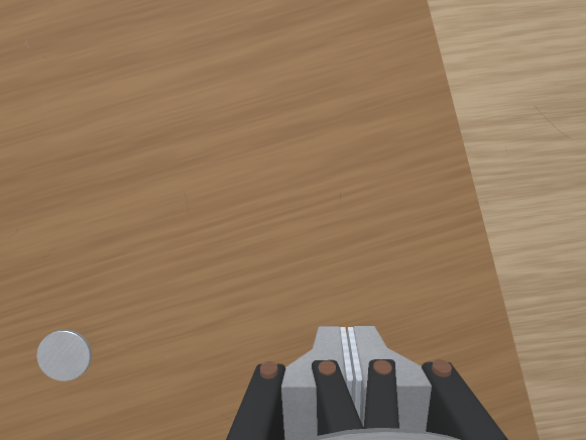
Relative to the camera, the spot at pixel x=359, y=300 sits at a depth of 14 centimeters.
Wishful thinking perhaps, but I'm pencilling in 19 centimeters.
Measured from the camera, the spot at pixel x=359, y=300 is 14 centimeters away.
